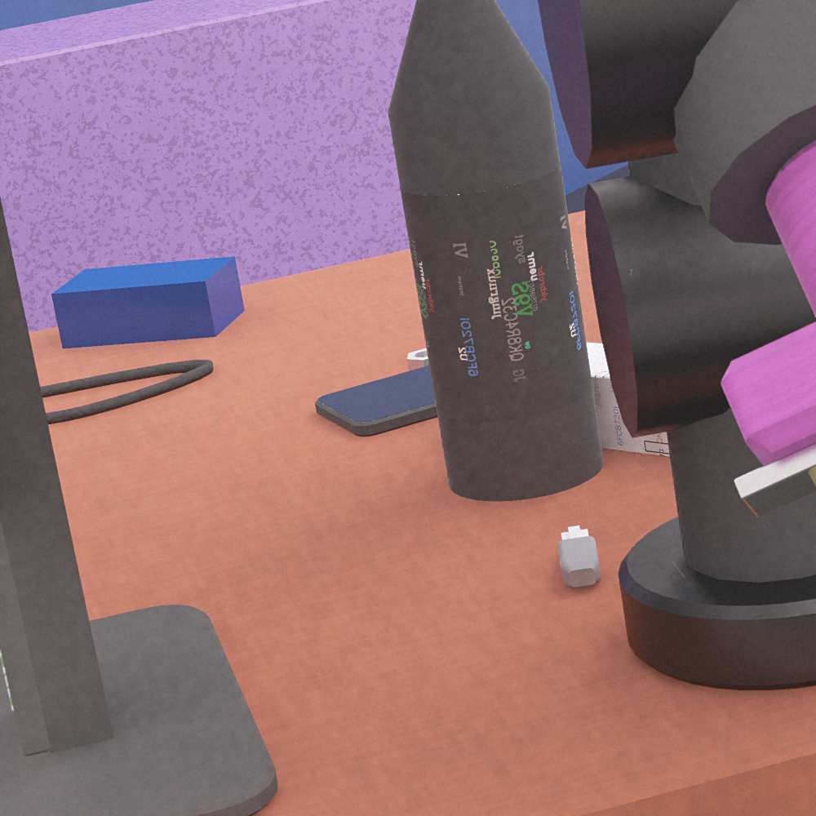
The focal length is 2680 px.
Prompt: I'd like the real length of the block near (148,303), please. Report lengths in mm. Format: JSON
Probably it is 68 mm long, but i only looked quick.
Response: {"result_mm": 116}

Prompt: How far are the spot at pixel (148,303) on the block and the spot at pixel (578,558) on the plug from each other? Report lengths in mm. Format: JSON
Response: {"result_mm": 558}

